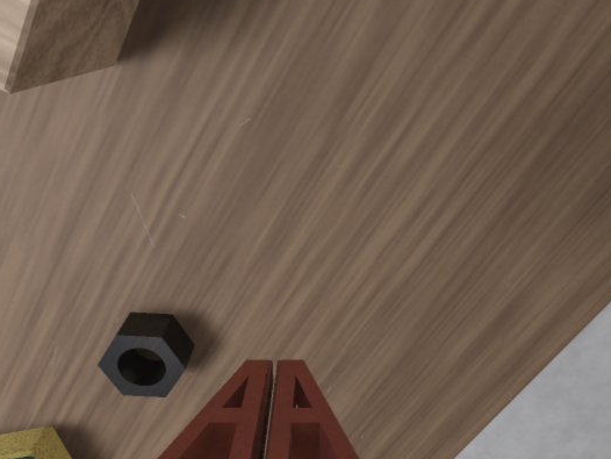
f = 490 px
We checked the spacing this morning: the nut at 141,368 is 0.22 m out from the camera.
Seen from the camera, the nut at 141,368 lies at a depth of 0.22 m.
